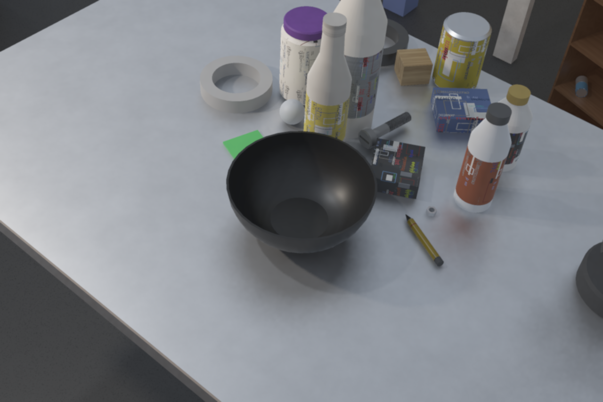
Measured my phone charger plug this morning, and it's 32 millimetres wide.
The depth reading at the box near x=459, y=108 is 1173 millimetres.
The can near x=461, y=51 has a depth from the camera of 1175 millimetres.
